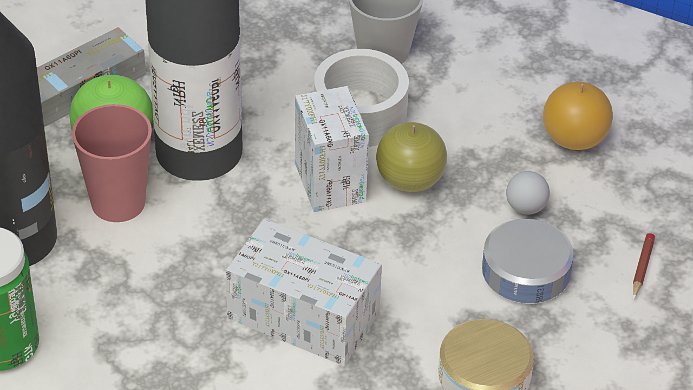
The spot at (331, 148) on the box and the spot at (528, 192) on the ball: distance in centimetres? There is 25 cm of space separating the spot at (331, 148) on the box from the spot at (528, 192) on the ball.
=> 25
